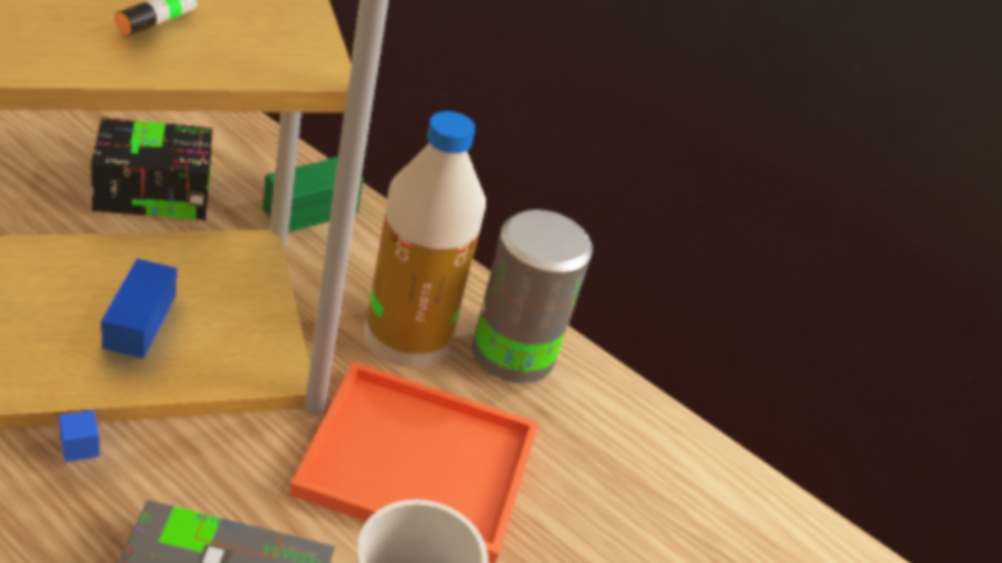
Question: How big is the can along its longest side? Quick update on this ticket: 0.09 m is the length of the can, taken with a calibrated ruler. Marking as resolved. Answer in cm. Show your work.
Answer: True size = 9.0 cm, as given
There's nothing to calculate: the length is 9.0 cm.
